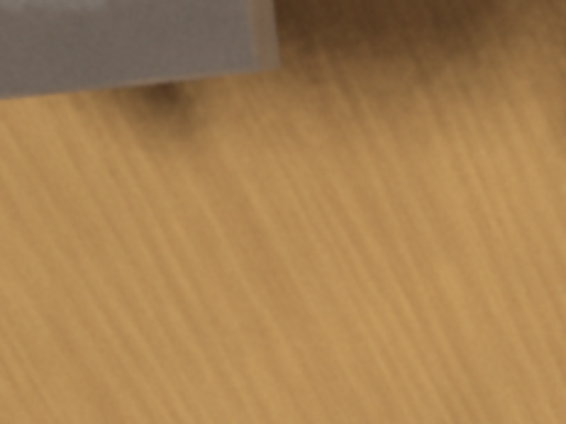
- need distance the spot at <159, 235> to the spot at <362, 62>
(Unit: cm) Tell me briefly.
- Somewhere around 5.7 cm.
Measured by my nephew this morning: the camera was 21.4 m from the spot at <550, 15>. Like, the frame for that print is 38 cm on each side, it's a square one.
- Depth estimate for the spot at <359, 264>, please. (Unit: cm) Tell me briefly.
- Somewhere near 22.6 cm.
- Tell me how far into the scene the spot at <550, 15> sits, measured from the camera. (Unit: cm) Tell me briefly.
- Roughly 21.4 cm. The 21.4 m figure must have the wrong number or unit.
